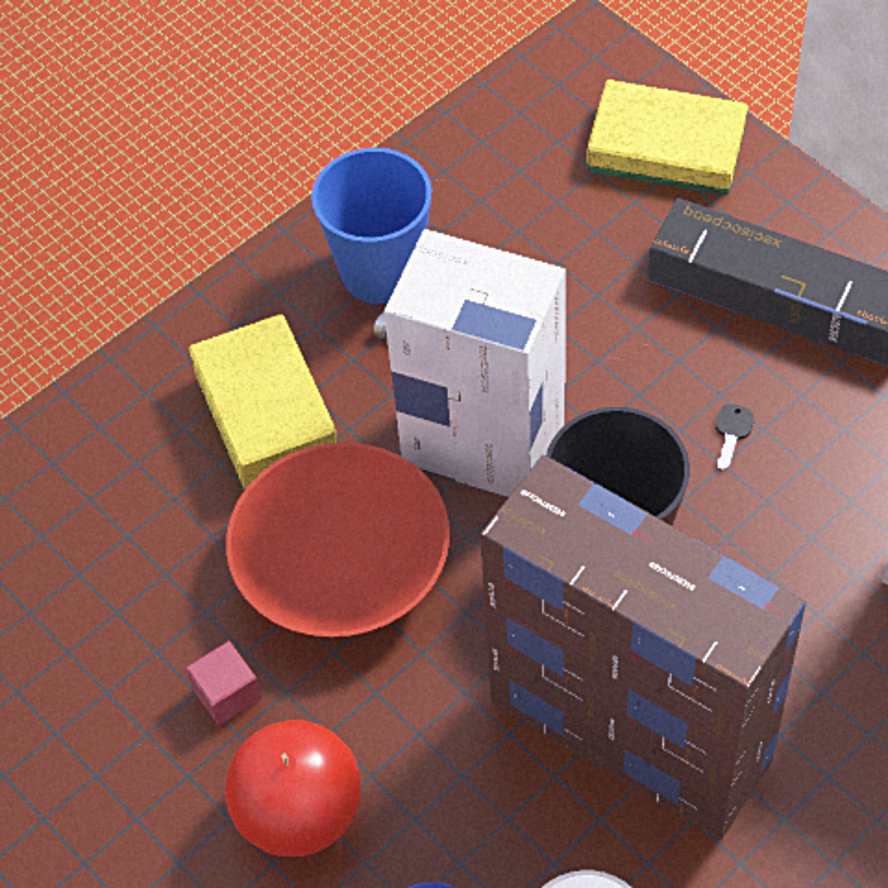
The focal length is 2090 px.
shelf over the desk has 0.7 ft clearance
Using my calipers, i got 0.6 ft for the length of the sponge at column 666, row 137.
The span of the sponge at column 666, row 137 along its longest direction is 0.6 ft.
